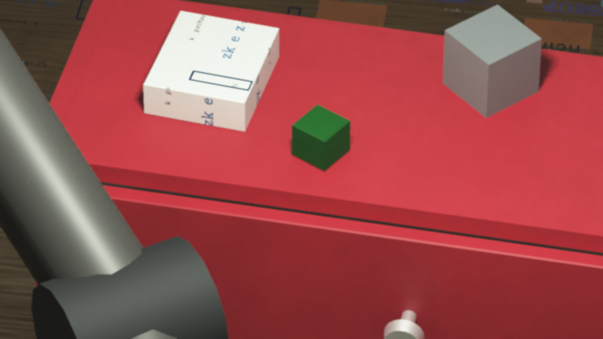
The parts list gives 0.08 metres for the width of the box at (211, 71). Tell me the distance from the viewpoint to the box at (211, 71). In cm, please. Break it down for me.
Real size ≈ 8.0 cm (as stated)
Endpoints: (155, 60), (266, 81)
Apparent size = √((266 − 155)² + (81 − 60)²) = 113 px
Focal length ≈ 3390 px
Distance from the camera = focal length × real size / apparent size = 3390 × 8.0 / 113 = 240.0 cm
